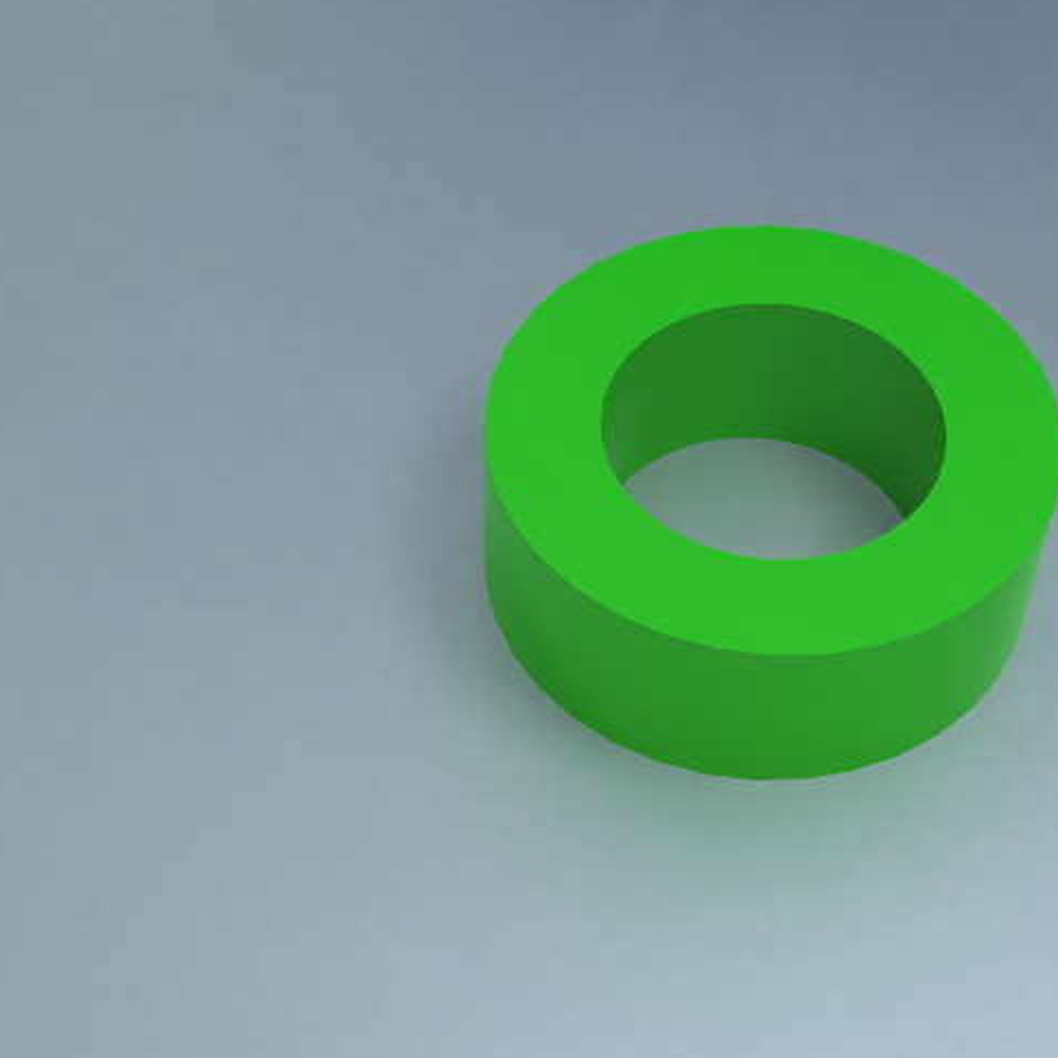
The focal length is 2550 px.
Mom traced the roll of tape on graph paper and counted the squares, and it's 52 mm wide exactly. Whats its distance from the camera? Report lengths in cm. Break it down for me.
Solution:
Actual size = 5.2 cm (your figure)
Edge pixels: (486, 502), (1056, 502)
Size in the image = 1056 - 486 = 570 px
Distance from the camera = focal length · actual size / size in the image = 2550 · 5.2 / 570 = 23.3 cm
